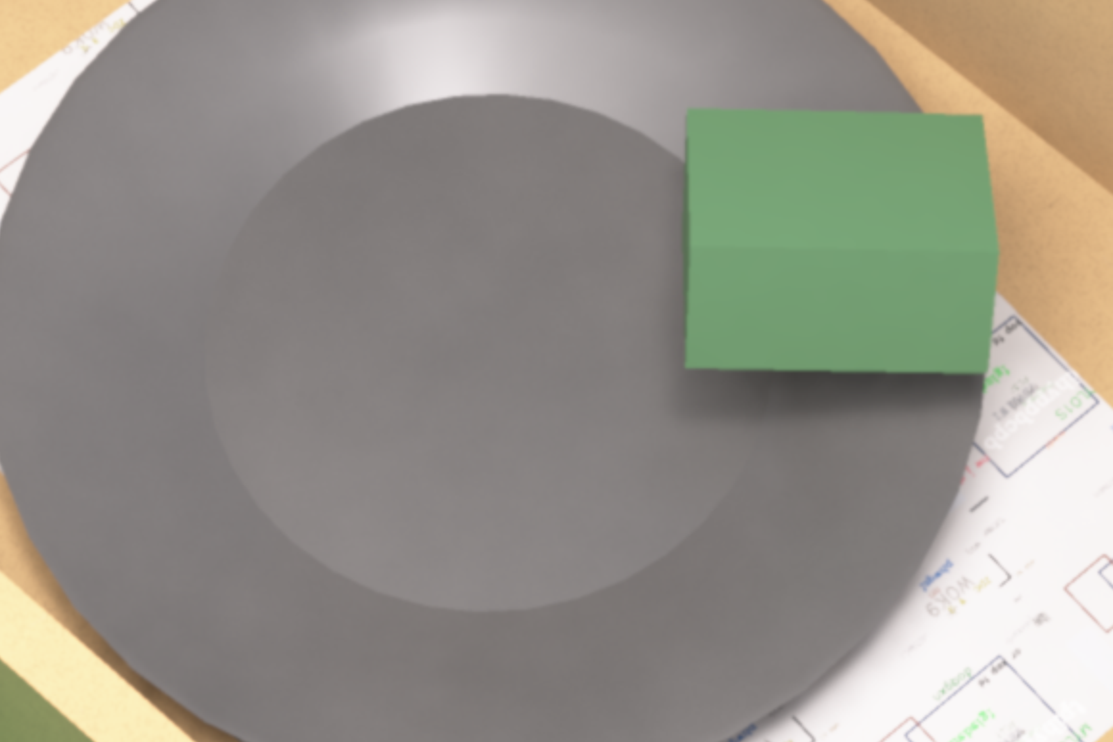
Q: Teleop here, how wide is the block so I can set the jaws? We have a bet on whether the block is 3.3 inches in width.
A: Close to 2.8 inches.
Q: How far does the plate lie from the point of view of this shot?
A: Close to 41.4 inches.
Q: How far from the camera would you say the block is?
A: I'd say 39 inches.
